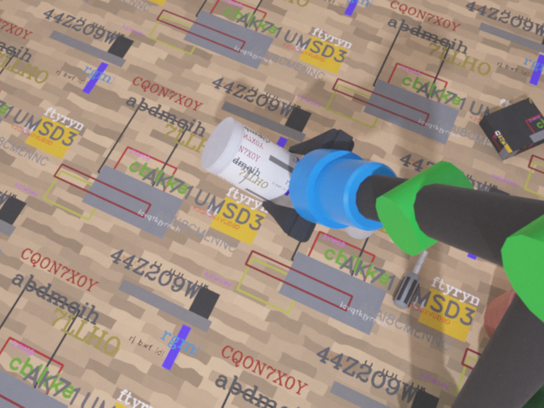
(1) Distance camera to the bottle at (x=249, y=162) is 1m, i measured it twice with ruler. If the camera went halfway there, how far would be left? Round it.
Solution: 0.5m
